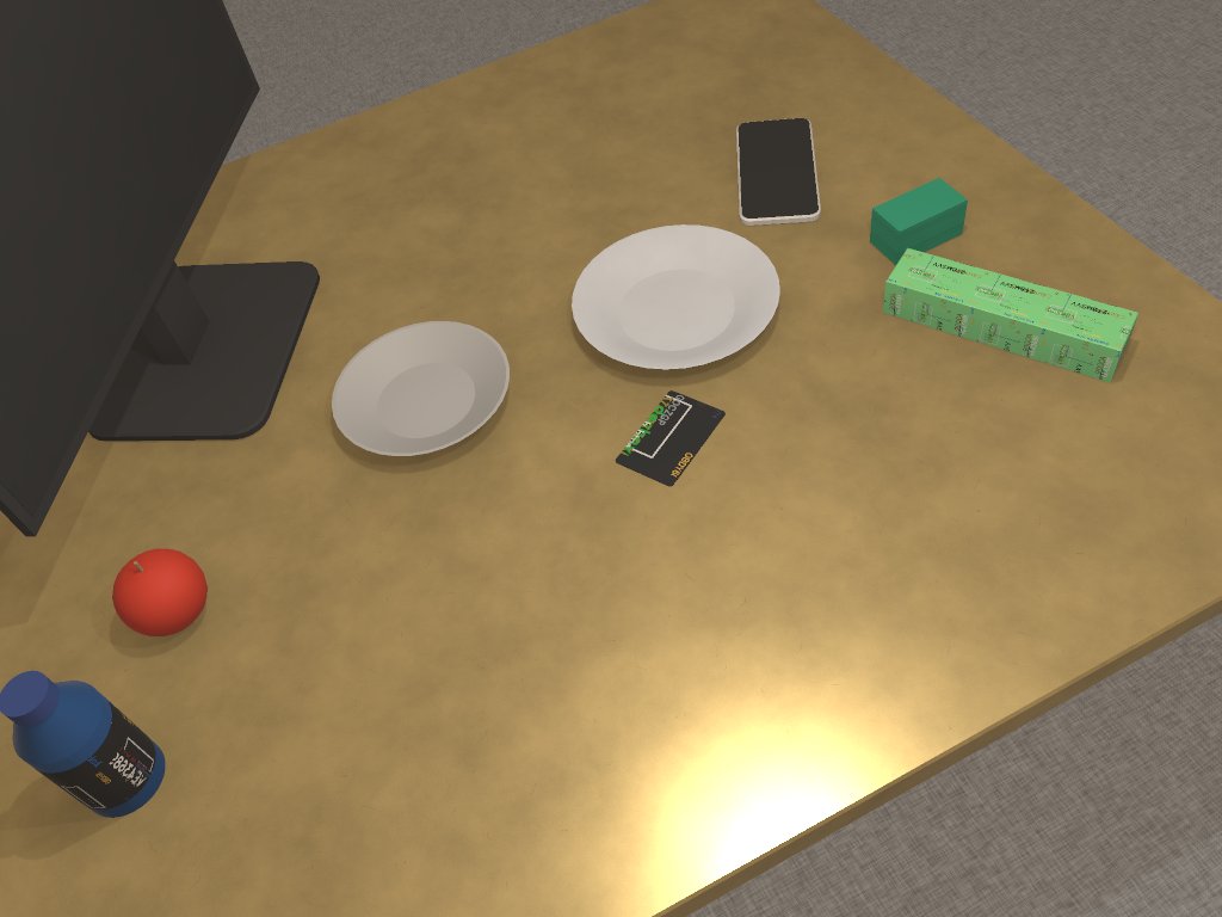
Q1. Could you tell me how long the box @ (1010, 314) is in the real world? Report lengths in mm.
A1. 189 millimeters

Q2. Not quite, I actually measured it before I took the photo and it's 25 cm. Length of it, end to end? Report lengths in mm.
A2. 250 millimeters

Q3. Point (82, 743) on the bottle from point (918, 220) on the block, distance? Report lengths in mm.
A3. 992 millimeters

